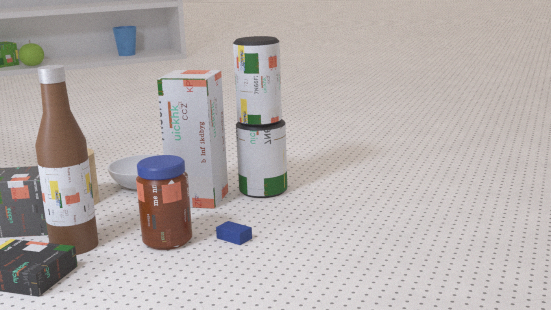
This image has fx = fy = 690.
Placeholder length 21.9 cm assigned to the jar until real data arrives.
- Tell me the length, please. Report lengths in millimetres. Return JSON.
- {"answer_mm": 118}
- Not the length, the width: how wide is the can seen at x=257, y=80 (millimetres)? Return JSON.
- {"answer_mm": 64}
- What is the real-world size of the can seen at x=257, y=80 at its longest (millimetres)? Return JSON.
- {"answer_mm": 128}
